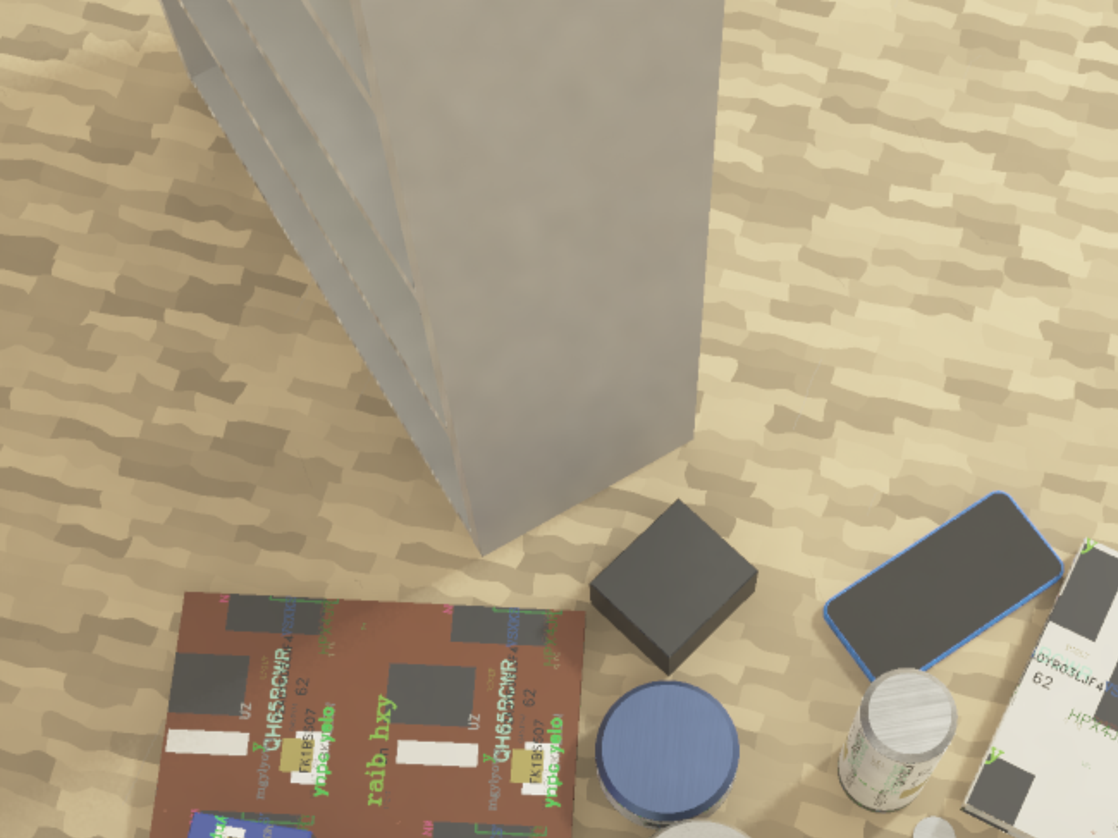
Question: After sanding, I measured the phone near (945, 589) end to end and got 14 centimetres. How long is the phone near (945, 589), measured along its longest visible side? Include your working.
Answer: True size = 14.0 cm (as stated)
There's nothing to calculate: the length is 14.0 cm.
